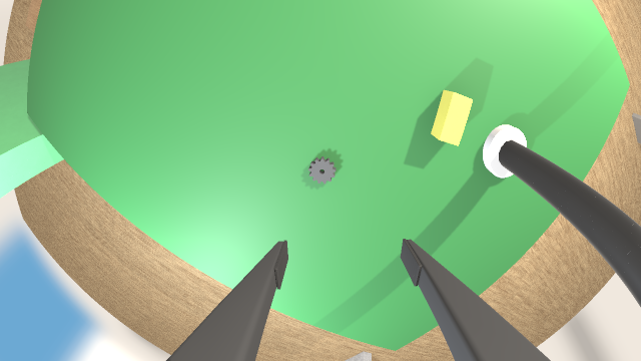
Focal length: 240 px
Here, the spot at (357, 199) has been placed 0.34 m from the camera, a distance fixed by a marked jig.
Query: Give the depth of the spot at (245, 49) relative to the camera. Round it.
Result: 0.27 m.
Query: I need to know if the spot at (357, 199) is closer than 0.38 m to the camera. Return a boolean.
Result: True
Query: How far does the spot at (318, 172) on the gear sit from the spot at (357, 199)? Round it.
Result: 0.07 m.
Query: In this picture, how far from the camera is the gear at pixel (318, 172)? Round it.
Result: 0.32 m.
